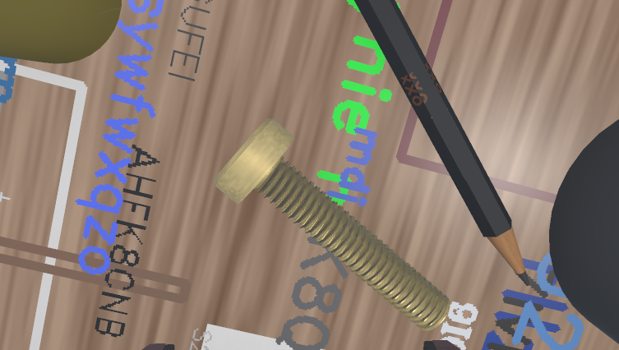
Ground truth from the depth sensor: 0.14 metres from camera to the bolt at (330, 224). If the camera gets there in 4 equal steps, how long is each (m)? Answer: 0.035
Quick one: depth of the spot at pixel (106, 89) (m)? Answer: 0.151
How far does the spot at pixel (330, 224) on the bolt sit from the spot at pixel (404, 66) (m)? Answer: 0.054
